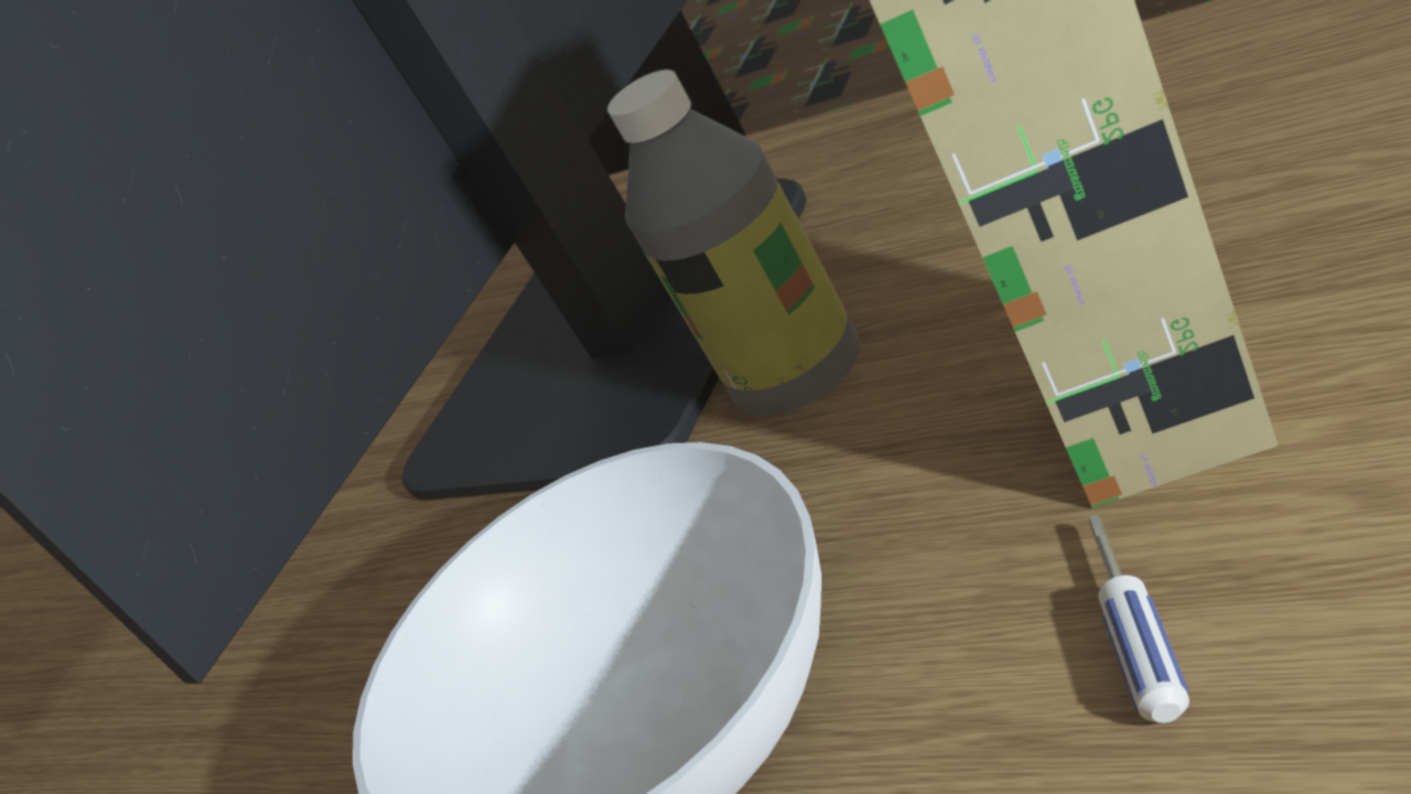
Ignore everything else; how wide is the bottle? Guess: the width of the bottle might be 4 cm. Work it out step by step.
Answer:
Distance from the camera ~ 56.0 cm
Endpoints: (658, 275), (791, 205)
Size in the image = sqrt((791 - 658)**2 + (275 - 205)**2) = 150 px
Focal length ~ 1380 px
Real size = distance from the camera * size in the image / focal length = 56.0 * 150 / 1380 = 6.1 cm
